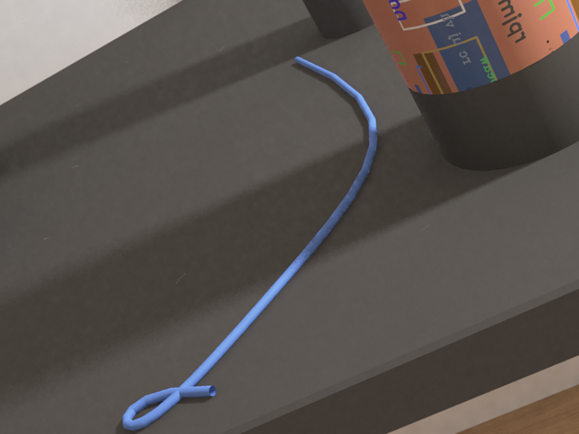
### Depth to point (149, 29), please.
Roughly 98.4 cm

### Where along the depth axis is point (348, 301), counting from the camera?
Roughly 34.2 cm

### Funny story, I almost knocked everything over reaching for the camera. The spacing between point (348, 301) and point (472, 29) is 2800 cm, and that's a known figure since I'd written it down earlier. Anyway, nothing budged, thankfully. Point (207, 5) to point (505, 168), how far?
Roughly 62.8 cm

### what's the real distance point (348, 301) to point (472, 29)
I think there's been a mix-up: it looks like 11.5 cm, not 2800 cm.

